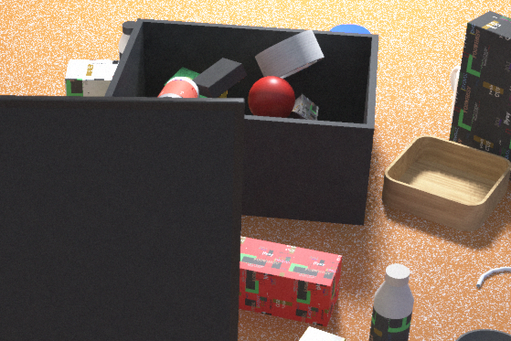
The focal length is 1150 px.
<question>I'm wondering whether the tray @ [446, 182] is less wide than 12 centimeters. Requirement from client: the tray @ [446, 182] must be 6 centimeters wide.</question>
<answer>no</answer>
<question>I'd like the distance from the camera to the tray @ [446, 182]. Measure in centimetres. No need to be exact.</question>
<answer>184 centimeters</answer>
